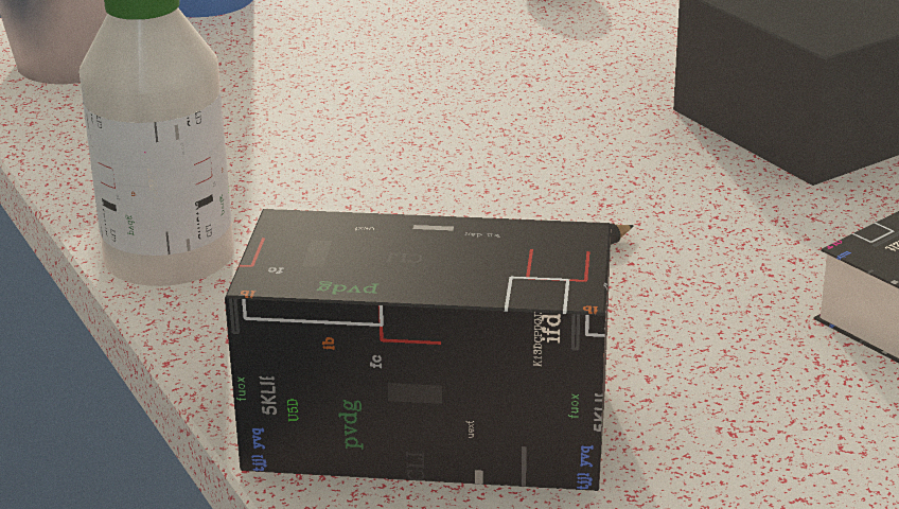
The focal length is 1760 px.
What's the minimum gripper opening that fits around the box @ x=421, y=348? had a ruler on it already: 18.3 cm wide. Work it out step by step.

Actual size = 18.3 cm, as given
There's nothing to calculate: the width is 18.3 cm.
